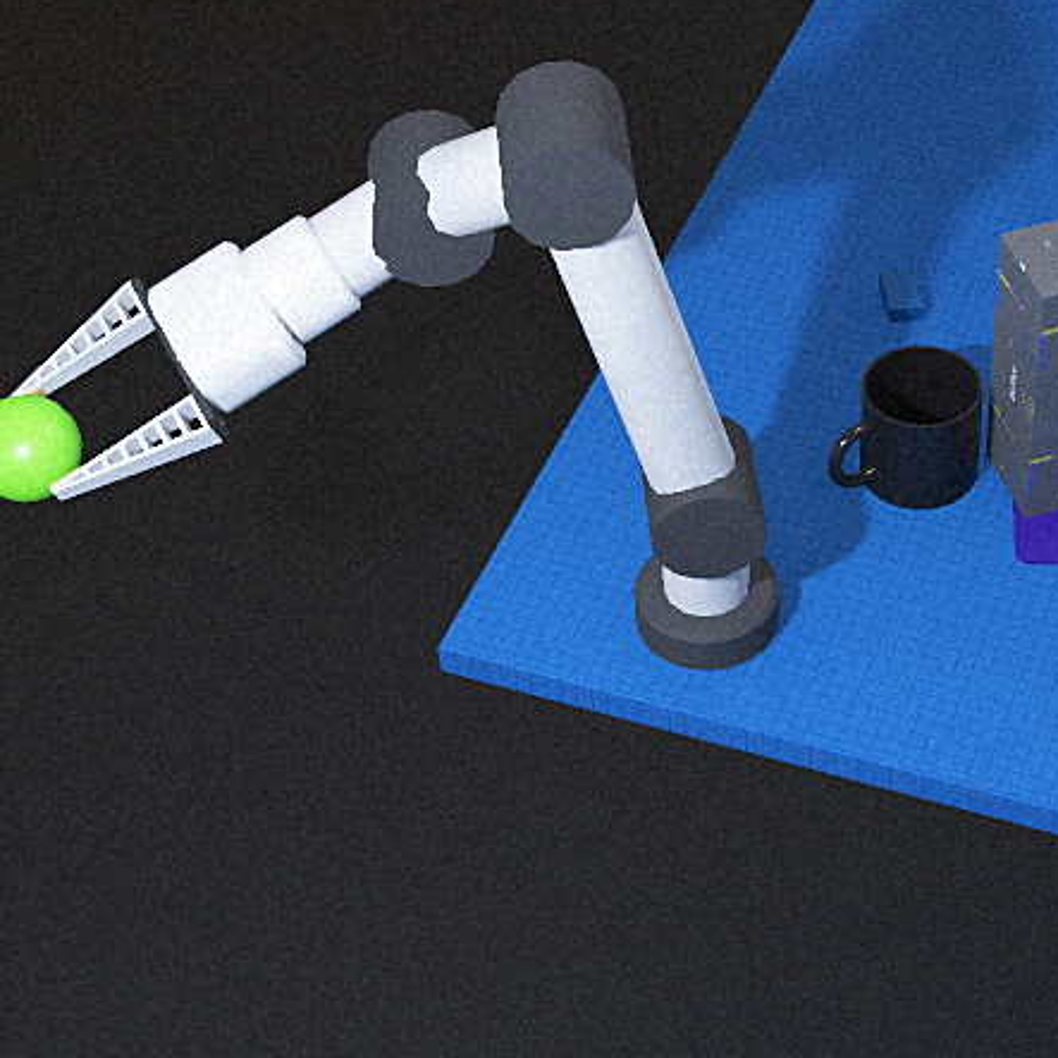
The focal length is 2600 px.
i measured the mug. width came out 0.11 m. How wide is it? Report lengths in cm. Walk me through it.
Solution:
Actual size = 11.0 cm (from the question)
No estimate is needed, so the answer is 11.0 cm.
